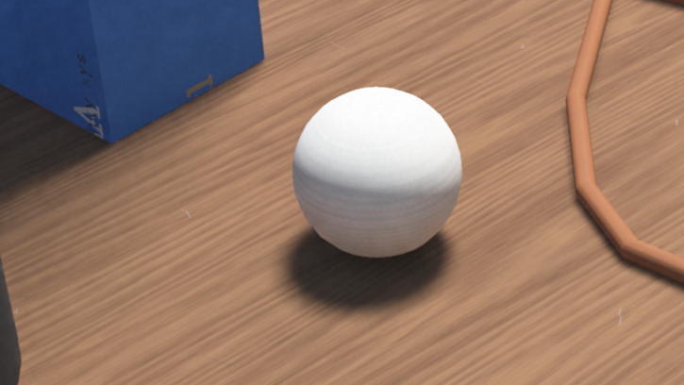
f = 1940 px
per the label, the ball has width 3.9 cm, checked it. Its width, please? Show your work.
Real span ≈ 3.9 cm (from the question)
So the width is 3.9 cm.
